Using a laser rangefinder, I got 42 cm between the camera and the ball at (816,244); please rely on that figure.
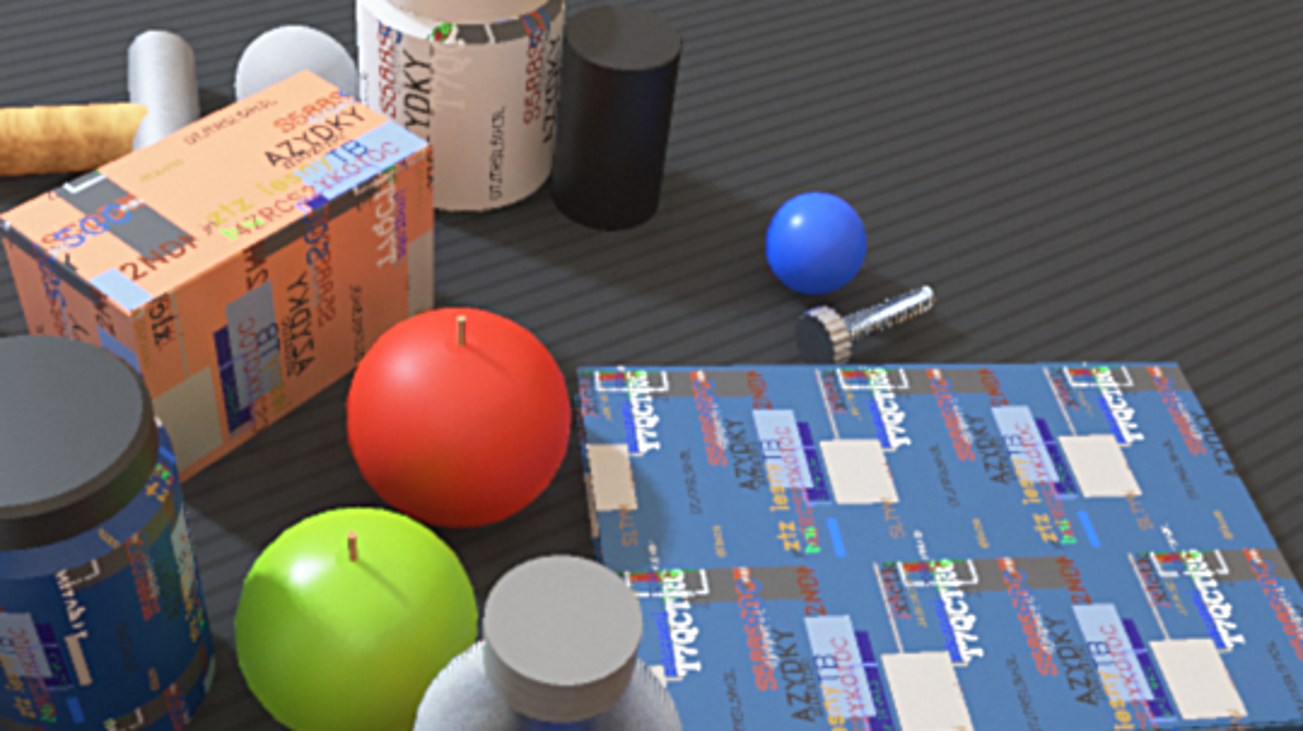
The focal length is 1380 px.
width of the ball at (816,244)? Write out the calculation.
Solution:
Distance from the camera ~ 42.0 cm (from the question)
Edges: (781, 279), (851, 209)
Span in pixels = sqrt((851 - 781)**2 + (279 - 209)**2) = 99 px
Real span = distance from the camera * span in pixels / focal length = 42.0 * 99 / 1380 = 3.0 cm
